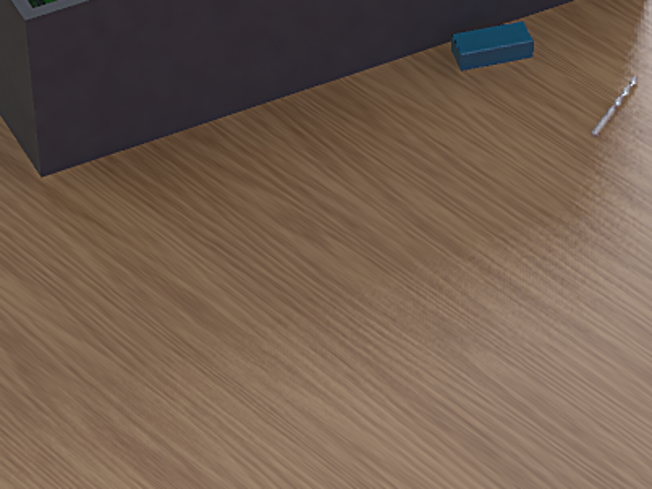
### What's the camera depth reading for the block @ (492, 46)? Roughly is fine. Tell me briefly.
The depth of the block @ (492, 46) is 278 cm.

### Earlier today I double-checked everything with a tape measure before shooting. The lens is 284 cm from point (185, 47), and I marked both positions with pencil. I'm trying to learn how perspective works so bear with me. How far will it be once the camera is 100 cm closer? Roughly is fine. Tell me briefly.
That would be 184 cm.

